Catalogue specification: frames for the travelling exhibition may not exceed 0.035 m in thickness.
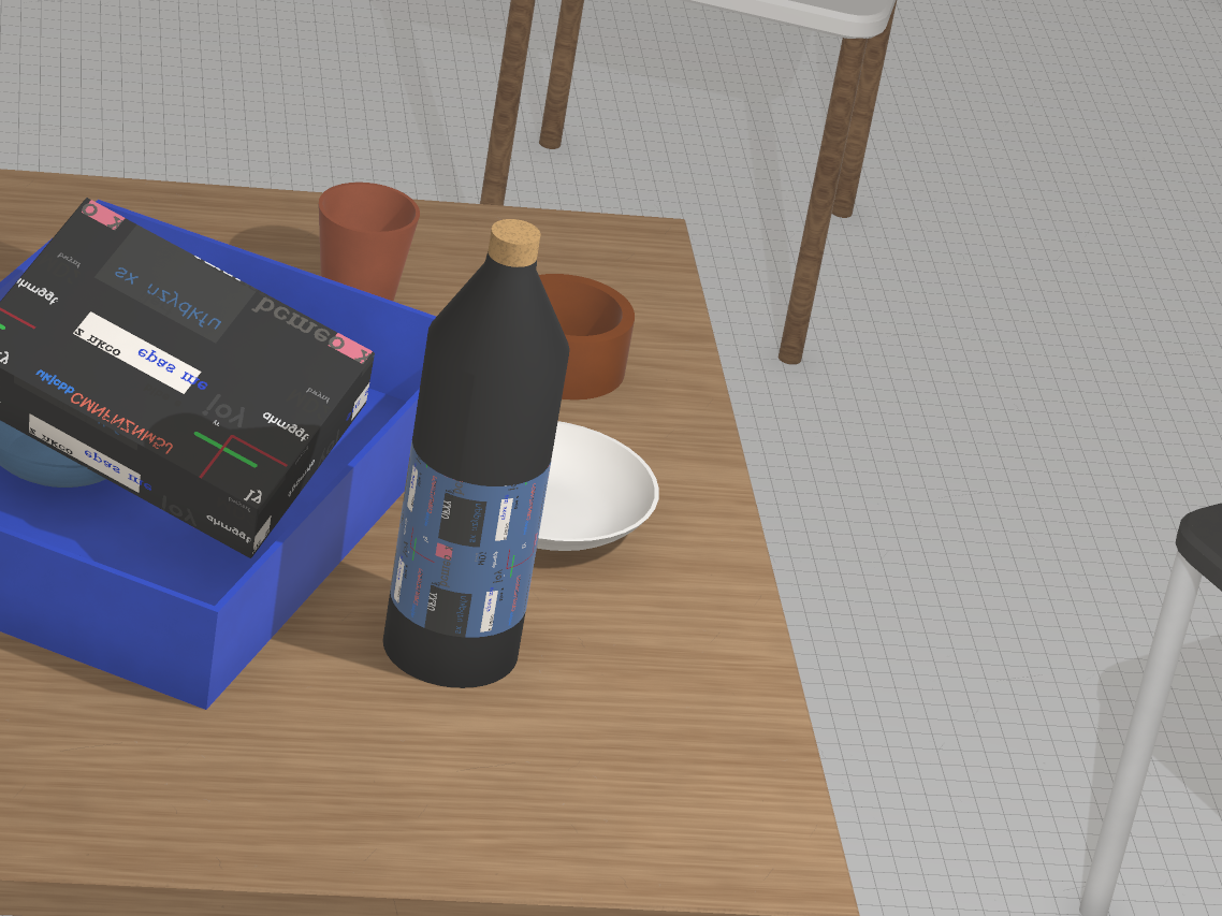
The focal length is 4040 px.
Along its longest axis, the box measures 0.2 m.
